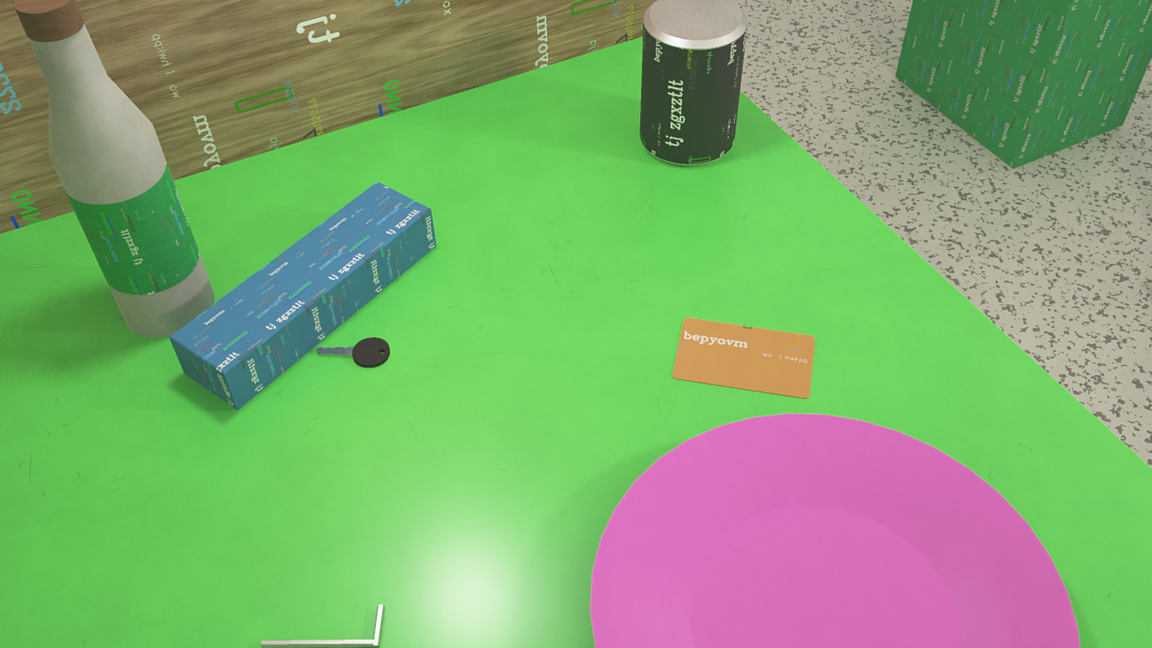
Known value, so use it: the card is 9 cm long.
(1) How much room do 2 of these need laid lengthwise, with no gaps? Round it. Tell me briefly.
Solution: That comes to 18 cm.
